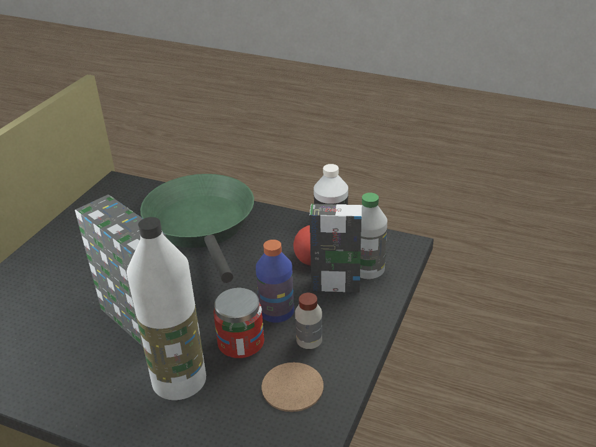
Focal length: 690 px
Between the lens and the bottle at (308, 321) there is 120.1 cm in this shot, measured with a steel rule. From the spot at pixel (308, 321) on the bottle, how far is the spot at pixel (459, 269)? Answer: 187.8 cm
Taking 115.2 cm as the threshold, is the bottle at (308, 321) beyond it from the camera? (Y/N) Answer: Y
